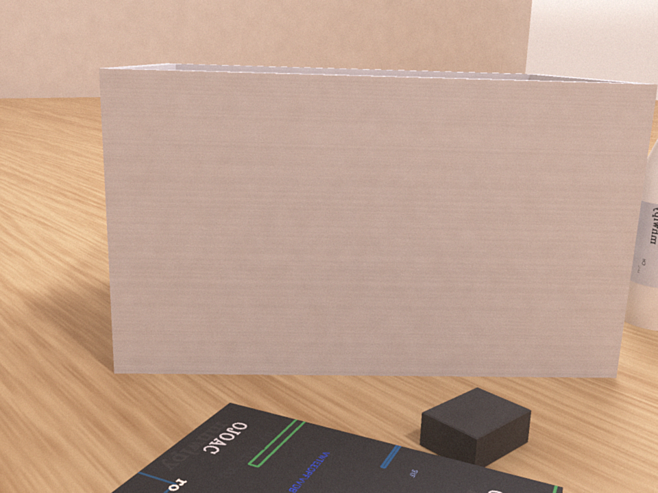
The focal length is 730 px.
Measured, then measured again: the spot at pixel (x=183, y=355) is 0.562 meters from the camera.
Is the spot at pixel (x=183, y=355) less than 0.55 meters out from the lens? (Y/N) N
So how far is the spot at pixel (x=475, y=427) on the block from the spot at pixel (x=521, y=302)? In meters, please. roughly 0.147 meters
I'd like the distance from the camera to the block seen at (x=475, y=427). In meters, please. roughly 0.447 meters
